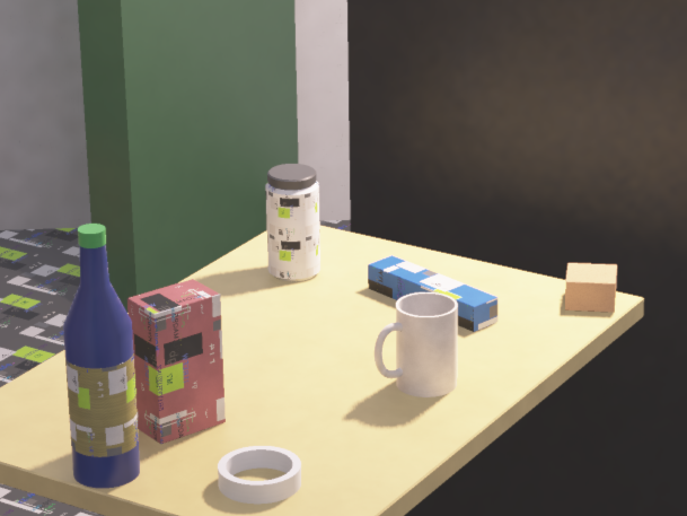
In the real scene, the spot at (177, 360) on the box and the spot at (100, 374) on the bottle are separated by 0.15 m, point to point.
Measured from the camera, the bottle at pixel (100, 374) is 2.58 m away.
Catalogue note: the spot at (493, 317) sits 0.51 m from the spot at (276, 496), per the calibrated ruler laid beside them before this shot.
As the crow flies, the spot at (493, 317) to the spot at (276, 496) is 0.51 m.
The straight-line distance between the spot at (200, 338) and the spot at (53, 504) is 1.47 m.
